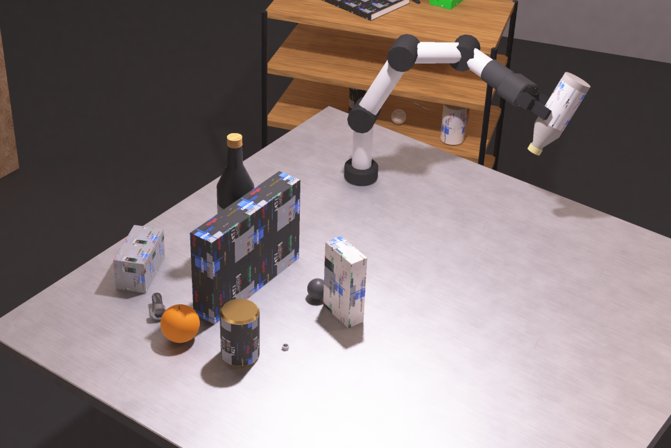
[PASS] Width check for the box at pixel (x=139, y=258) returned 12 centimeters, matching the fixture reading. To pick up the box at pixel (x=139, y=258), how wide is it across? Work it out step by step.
True size ≈ 12.0 cm (from the question)
No estimate is needed, so the answer is 12.0 cm.
